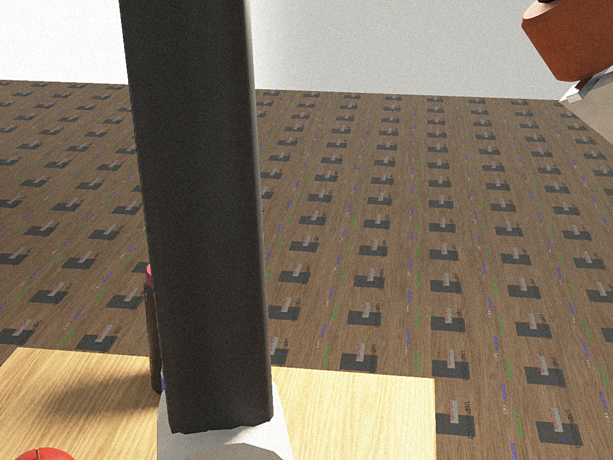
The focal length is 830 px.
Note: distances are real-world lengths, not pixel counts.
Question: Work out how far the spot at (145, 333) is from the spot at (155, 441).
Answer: approx. 162 centimetres

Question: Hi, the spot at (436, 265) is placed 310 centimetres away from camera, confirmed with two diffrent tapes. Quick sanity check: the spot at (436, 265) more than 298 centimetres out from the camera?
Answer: yep

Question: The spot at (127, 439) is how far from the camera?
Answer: approx. 94 centimetres

